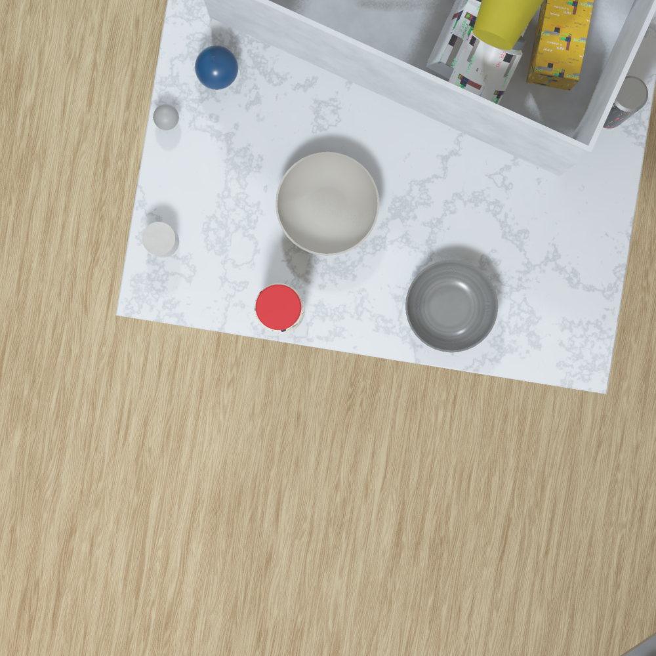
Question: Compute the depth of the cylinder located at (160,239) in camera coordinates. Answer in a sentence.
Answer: The range from the camera to the cylinder located at (160,239) is 5.8 feet.

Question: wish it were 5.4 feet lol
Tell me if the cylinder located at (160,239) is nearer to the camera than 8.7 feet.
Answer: yep

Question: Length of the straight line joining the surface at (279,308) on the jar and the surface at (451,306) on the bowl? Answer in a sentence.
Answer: Measured point to point, the surface at (279,308) on the jar and the surface at (451,306) on the bowl are 1 foot apart.

